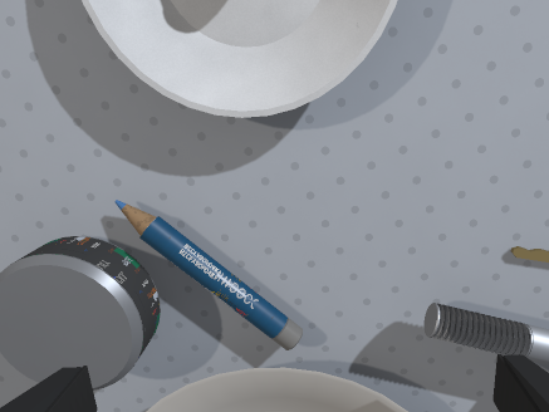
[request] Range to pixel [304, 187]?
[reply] About 23.1 cm.
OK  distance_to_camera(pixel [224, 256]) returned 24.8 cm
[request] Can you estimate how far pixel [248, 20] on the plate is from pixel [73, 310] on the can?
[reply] About 17.2 cm.
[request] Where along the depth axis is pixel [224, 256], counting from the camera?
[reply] 24.8 cm.
